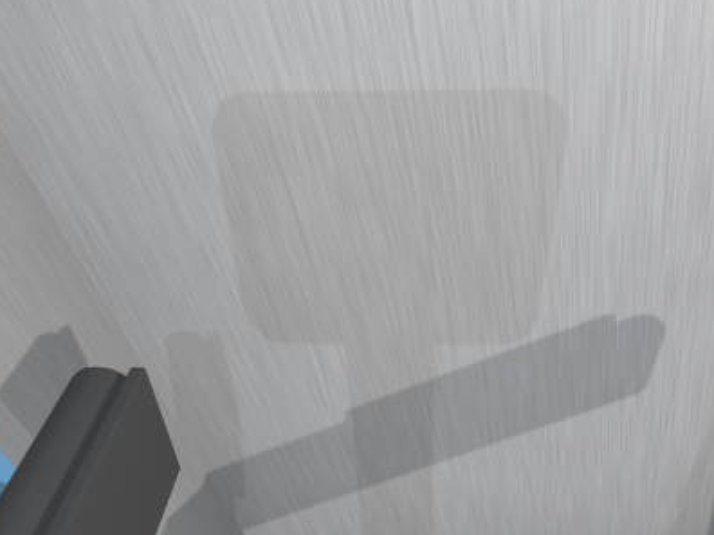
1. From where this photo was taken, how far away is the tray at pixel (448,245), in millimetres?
99 mm
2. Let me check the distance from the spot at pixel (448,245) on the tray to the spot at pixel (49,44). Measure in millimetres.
57 mm
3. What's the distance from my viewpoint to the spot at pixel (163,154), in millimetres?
95 mm
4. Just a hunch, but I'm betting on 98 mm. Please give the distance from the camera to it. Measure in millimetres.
95 mm
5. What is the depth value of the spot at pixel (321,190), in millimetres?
96 mm
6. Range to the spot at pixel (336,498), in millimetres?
140 mm
